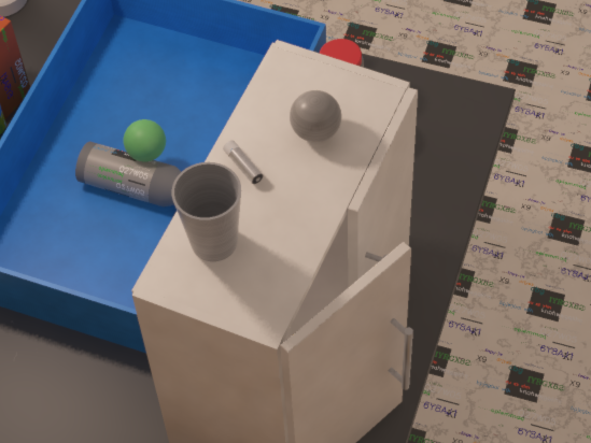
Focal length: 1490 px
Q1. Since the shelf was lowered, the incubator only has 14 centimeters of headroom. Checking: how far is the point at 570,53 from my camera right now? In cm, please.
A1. 359 centimeters

